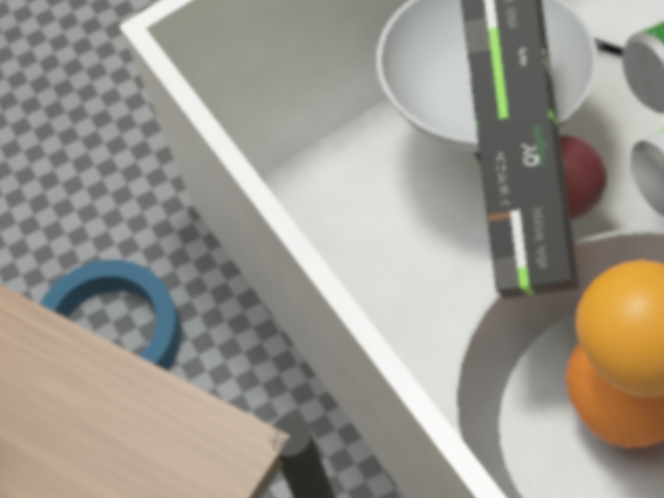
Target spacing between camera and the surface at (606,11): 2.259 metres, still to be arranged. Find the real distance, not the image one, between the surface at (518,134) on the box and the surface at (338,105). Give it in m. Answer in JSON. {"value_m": 0.22}
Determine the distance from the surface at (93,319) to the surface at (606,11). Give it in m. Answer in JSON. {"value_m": 0.432}
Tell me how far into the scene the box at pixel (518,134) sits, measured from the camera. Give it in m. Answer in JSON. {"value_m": 1.151}
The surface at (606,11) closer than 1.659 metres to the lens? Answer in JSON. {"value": true}
